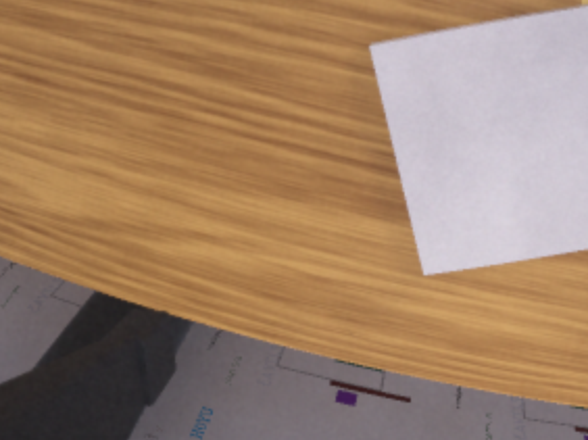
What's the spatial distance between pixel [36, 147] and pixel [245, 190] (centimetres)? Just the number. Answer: 9
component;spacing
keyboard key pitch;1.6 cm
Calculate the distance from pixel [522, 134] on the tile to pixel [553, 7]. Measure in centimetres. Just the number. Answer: 4
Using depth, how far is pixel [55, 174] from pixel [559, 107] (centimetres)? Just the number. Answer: 20
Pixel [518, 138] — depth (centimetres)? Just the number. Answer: 21
